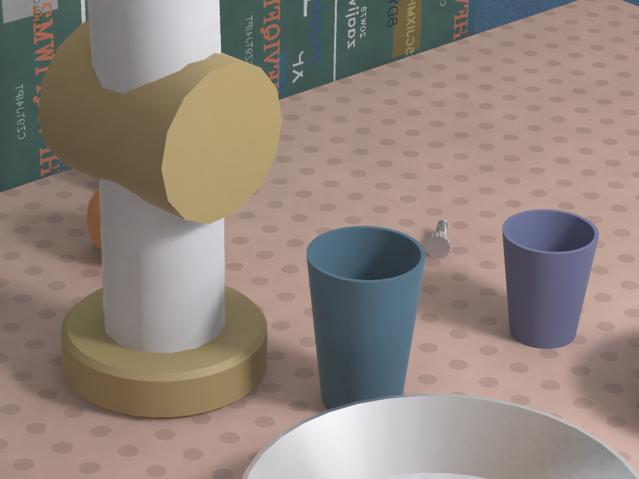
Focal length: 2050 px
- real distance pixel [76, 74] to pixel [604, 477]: 0.41m
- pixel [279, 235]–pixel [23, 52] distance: 0.38m
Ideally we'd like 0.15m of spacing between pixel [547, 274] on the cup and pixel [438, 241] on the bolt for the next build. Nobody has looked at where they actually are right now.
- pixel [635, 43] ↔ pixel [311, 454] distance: 0.8m
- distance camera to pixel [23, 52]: 1.81m
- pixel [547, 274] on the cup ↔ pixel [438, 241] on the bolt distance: 0.16m
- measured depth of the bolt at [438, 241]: 1.52m
